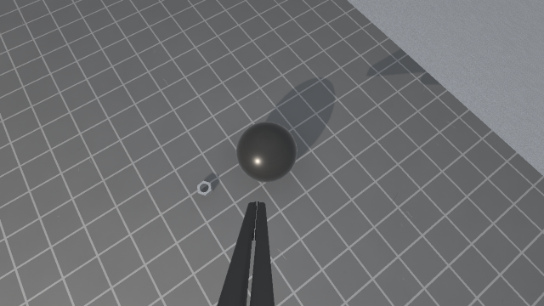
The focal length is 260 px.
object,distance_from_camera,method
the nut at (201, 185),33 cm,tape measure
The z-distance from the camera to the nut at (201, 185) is 33 cm.
